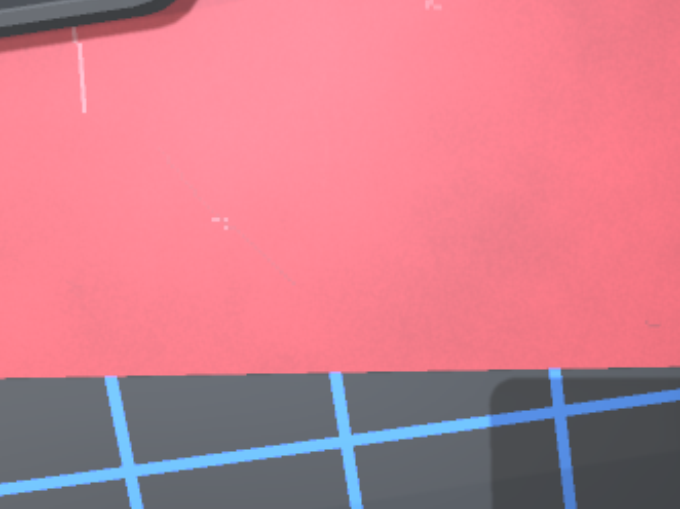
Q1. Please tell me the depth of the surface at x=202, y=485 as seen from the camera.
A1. 13 cm or so.

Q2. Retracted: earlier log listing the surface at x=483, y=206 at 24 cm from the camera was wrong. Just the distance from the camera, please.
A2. That's 12 cm.

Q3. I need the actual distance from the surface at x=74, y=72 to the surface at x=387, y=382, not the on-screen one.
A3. About 7 cm apart.

